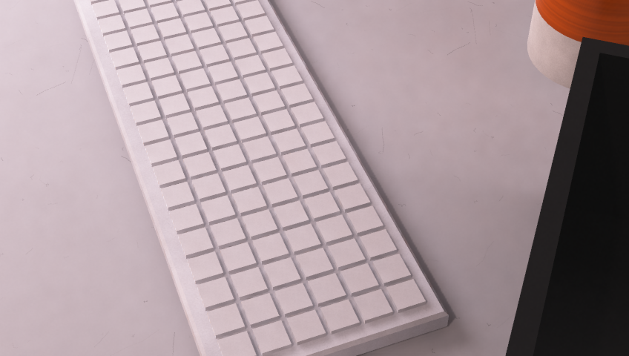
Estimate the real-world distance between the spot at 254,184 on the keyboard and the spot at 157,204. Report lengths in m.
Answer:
0.058
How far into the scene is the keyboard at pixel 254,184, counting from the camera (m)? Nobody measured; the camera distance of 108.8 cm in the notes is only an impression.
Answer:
0.608
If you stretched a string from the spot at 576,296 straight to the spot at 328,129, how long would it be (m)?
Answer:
0.18
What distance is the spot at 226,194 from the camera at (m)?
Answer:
0.606
